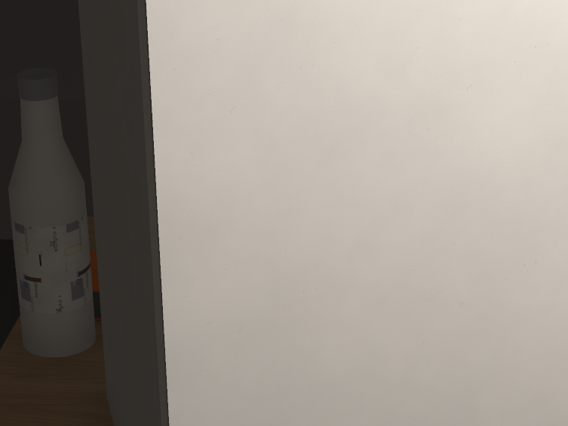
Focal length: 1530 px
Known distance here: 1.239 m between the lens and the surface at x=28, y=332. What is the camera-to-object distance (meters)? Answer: 1.239 m
